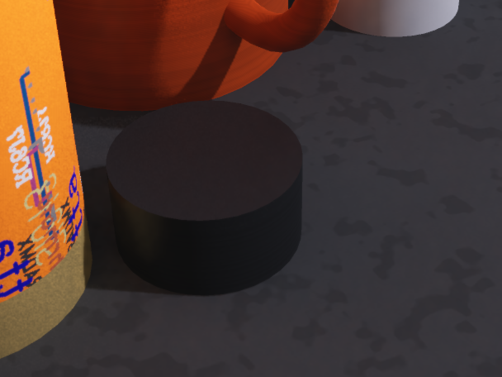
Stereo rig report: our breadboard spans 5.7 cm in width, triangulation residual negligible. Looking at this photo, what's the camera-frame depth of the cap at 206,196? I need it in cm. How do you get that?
Actual span ≈ 4.2 cm
Edge pixels: (111, 210), (301, 184)
Span in the image = √((301 - 111)² + (210 - 184)²) = 192 px
Focal length ≈ 1030 px
Distance = focal length · actual span / span in the image = 1030 · 4.2 / 192 = 22.5 cm
